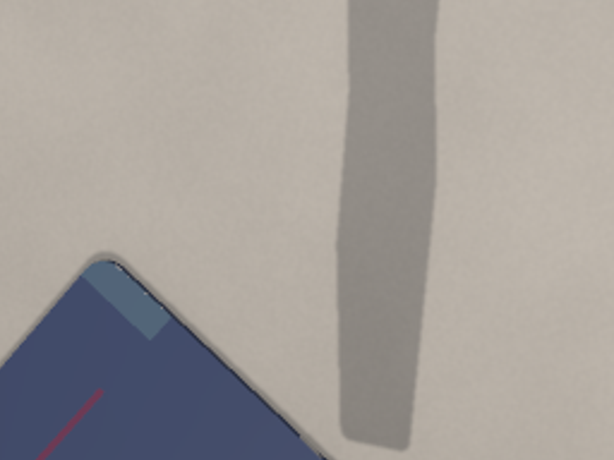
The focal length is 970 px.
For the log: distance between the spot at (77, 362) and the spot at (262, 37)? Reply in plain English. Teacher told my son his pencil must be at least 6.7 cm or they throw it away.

Going straight from the spot at (77, 362) to the spot at (262, 37) covers 4.7 cm.

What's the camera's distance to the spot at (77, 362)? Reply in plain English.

Along the camera's viewing axis, the spot at (77, 362) is 12.8 cm out.

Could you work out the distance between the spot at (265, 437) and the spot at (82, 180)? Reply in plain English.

The distance from the spot at (265, 437) to the spot at (82, 180) is 3.8 cm.

